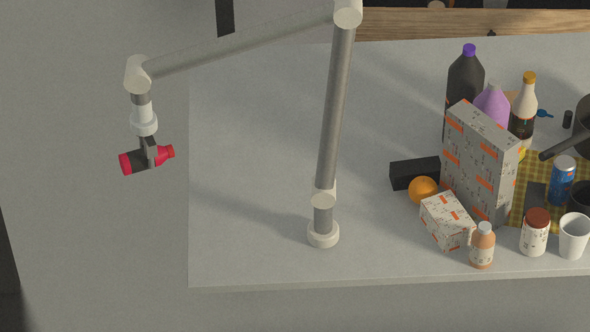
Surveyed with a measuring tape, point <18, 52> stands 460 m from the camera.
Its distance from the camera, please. About 464cm, going by the photo. Is 460 m a typo?
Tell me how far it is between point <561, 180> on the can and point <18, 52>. 222cm.
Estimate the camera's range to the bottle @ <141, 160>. 294cm.
